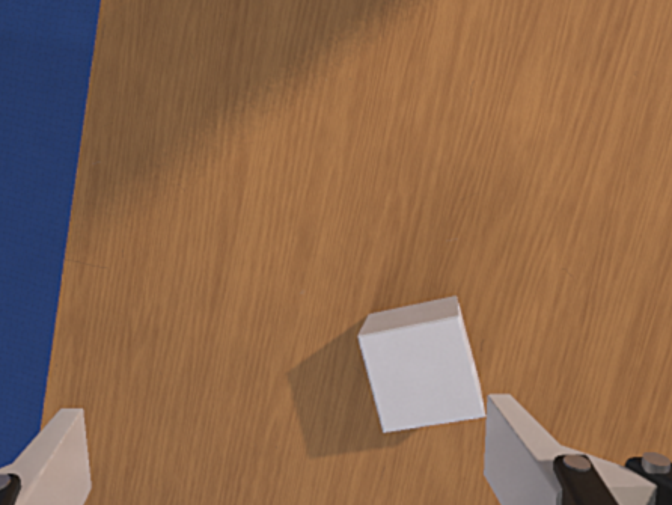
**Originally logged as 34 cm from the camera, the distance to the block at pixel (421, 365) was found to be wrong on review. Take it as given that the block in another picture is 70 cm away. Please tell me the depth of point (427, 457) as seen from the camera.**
29.6 cm

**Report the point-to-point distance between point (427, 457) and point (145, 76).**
24.2 cm

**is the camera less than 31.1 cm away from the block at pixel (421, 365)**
yes

